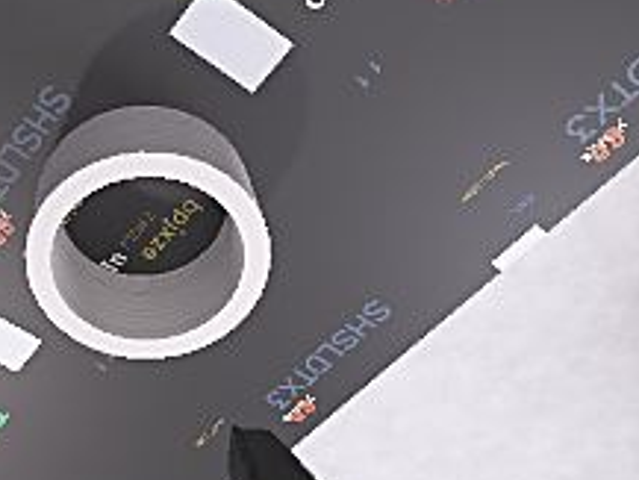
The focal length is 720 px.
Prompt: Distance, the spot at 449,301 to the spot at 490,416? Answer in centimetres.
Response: About 124.6 cm.

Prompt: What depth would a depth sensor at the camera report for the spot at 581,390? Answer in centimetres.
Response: About 157.5 cm.

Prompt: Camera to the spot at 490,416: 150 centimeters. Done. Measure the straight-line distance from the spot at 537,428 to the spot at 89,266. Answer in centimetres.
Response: About 135.5 cm.

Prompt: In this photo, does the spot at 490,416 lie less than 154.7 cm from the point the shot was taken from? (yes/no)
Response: Yes.

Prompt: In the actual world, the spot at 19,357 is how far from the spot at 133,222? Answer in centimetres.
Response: About 9.4 cm.

